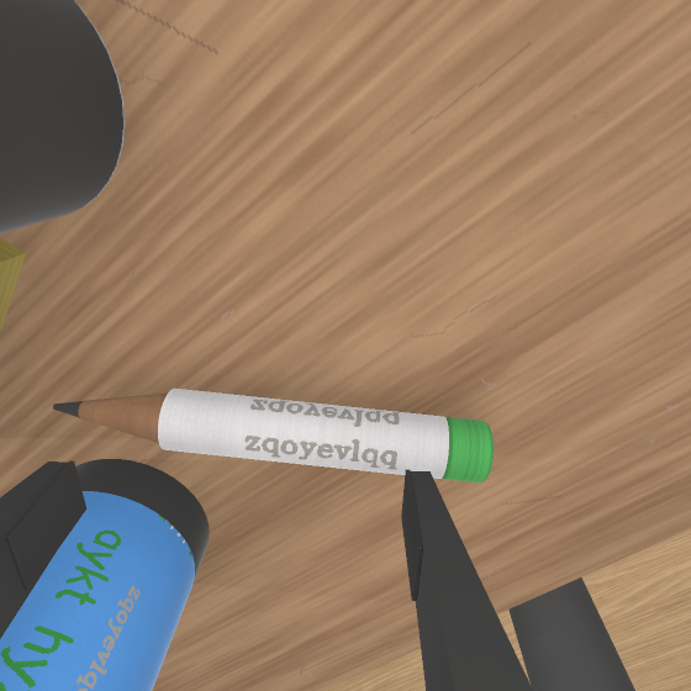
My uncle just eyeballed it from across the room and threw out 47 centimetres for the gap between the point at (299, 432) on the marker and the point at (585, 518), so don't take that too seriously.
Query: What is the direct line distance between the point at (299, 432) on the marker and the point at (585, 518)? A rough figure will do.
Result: 10 centimetres.
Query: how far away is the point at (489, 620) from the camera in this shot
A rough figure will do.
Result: 7 centimetres.
